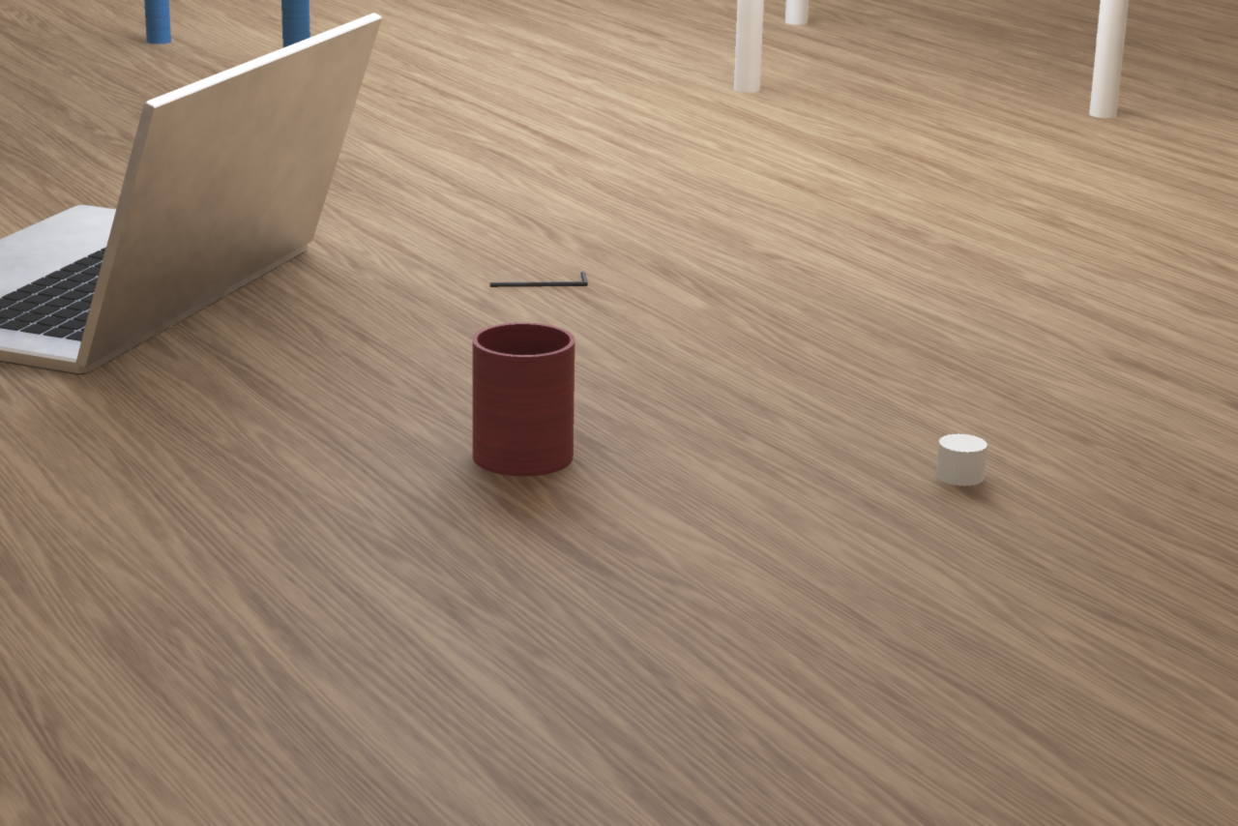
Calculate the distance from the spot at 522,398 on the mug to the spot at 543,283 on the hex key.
0.39 m

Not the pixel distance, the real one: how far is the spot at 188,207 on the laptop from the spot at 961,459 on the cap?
0.58 m

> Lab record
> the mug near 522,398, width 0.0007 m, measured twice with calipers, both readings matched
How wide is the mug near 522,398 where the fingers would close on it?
About 0.06 m, going by the photo. Is 0.0007 m a typo?

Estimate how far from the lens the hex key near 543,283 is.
1.76 m

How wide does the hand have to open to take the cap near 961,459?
0.03 m

